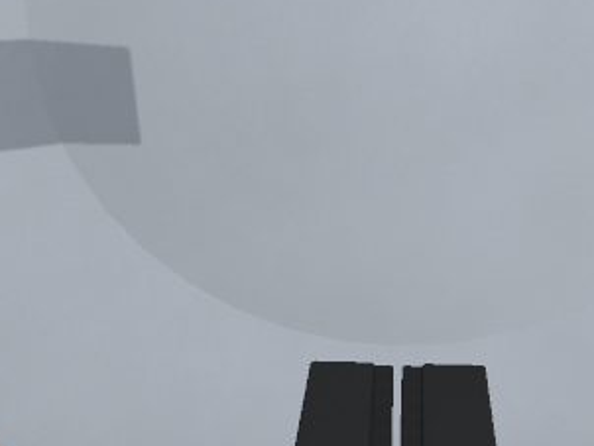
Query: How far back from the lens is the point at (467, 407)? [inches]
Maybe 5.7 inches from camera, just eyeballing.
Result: about 4.7 inches
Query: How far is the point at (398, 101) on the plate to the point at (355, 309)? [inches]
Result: about 1.9 inches
